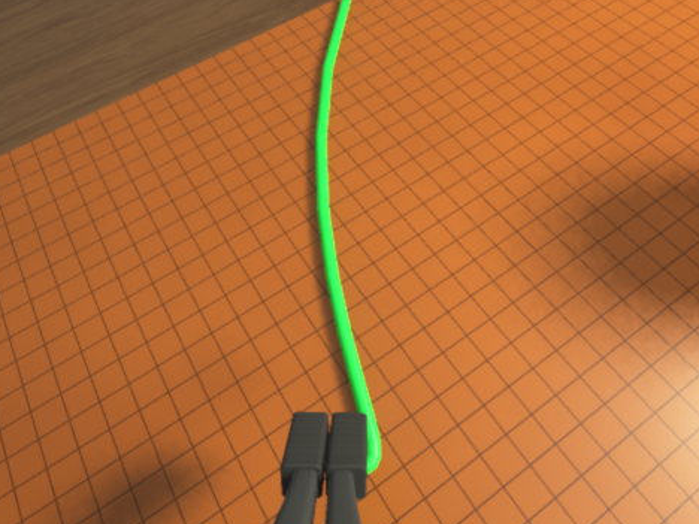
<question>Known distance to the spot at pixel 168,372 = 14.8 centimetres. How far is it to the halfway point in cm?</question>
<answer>It works out to 7.4 centimetres.</answer>
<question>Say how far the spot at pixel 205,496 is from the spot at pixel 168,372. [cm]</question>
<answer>It comes to 3.8 centimetres.</answer>
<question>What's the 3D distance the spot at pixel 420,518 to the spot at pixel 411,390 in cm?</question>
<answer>I get 3.2 centimetres.</answer>
